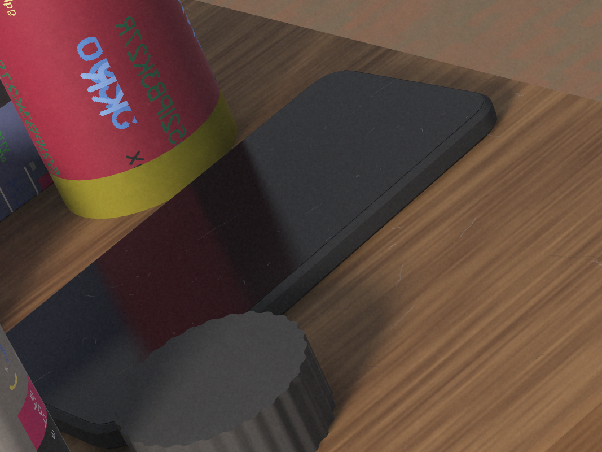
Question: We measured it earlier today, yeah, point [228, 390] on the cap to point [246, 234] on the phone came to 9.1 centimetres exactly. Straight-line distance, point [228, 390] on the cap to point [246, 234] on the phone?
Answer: Straight line: 9.1 centimetres.

